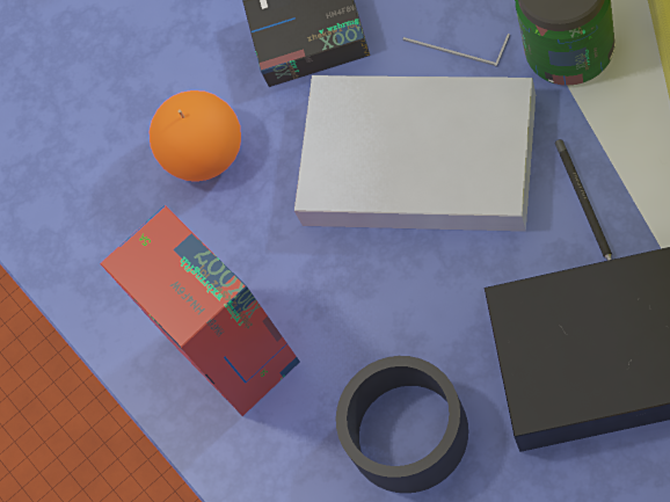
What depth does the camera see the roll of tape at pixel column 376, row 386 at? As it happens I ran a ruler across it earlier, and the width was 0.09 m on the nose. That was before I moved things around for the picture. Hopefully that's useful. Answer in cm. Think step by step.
Physical size: about 9.0 cm, as given
Edges: (346, 452), (458, 396)
Size in the image = sqrt((458 - 346)^2 + (452 - 396)^2) = 125 px
Focal length: about 1630 px
Distance from the camera = focal length * physical size / size in the image = 1630 * 9.0 / 125 = 117.4 cm
